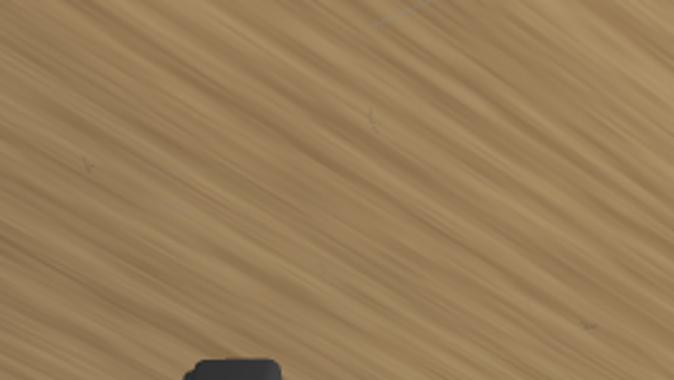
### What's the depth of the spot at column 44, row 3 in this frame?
218 millimeters

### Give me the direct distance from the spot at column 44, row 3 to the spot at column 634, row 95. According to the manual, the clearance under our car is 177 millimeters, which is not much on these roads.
121 millimeters

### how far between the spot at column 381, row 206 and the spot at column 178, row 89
50 millimeters

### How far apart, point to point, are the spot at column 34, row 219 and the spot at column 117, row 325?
33 millimeters

